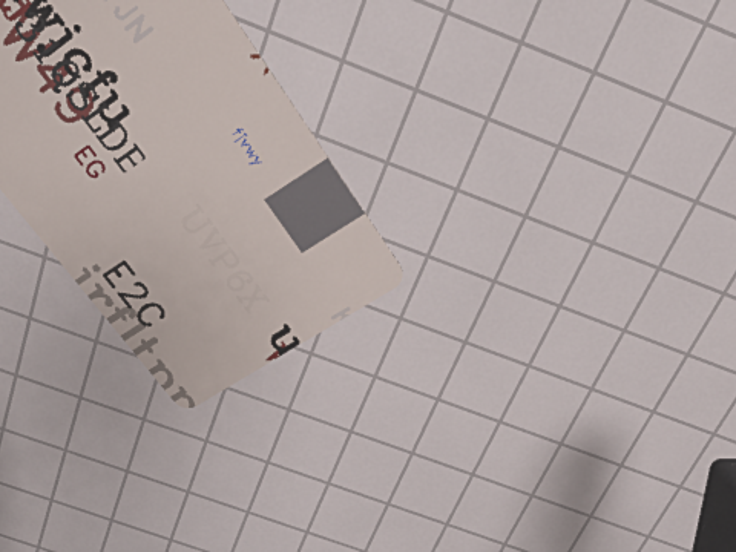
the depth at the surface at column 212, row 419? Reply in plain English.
About 14.8 cm.
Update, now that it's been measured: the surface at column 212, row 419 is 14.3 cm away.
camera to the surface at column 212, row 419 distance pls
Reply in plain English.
That's given as 14.3 cm.
